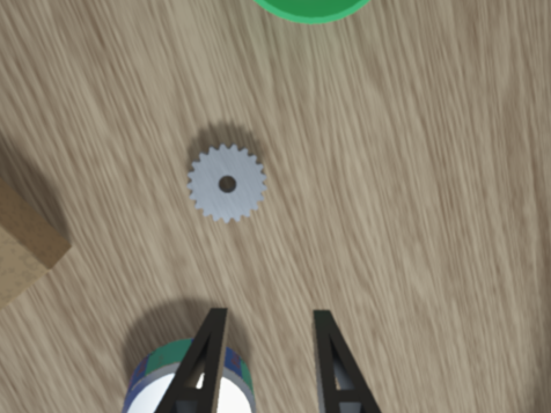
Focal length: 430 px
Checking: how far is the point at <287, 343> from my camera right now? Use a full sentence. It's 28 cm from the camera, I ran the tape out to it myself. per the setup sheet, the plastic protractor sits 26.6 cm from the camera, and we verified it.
The camera sees the point at <287, 343> at a depth of 28 cm.
